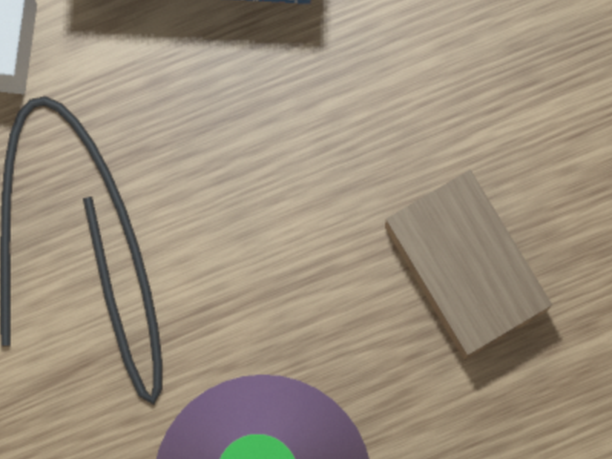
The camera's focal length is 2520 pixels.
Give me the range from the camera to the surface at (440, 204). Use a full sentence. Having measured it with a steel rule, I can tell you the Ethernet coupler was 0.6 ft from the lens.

The z-distance from the camera to the surface at (440, 204) is 4 ft.

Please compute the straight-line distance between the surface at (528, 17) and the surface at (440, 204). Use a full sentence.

A straight line from the surface at (528, 17) to the surface at (440, 204) would be 0.4 ft long.

